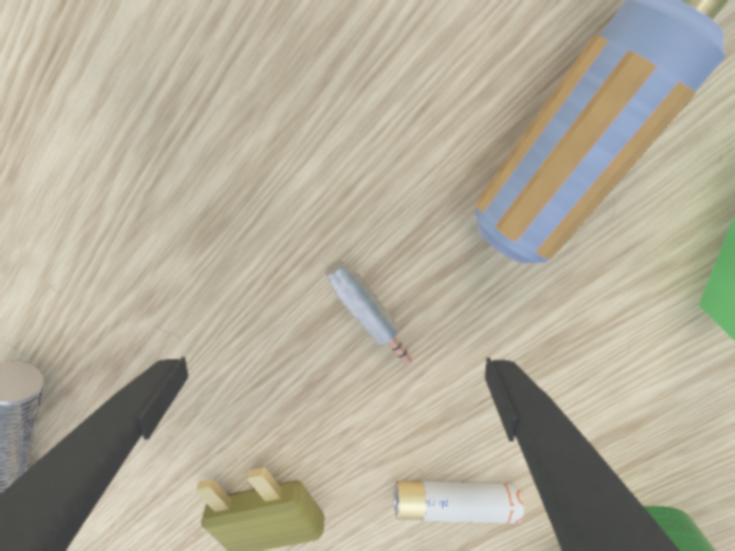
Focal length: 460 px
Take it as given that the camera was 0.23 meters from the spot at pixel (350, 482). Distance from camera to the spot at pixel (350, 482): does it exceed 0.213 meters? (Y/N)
Y

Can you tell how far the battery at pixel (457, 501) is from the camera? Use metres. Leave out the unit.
0.218

